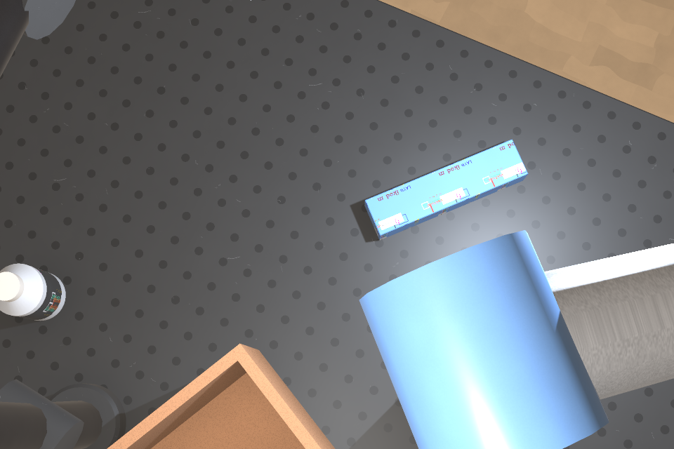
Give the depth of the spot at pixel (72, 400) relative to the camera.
It's 106.6 centimetres away.
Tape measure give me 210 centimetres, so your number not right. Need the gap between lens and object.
The camera is 210 centimetres from the spot at pixel (72, 400).
